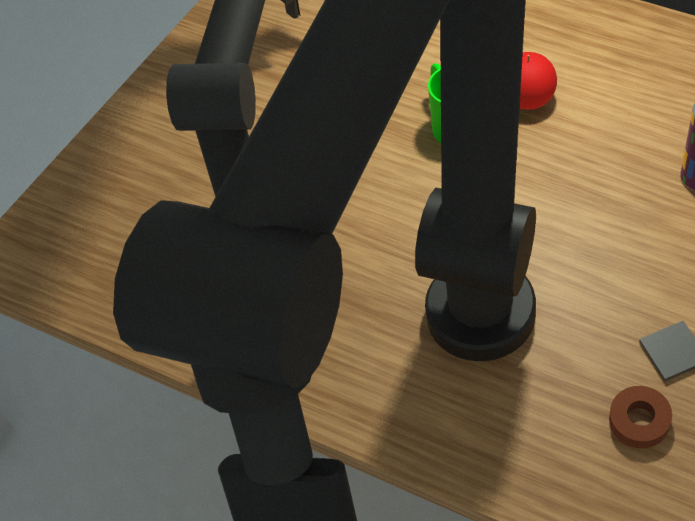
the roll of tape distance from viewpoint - 118.8 cm.
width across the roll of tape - 7 cm.
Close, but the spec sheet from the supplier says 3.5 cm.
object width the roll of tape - 3.5 cm.
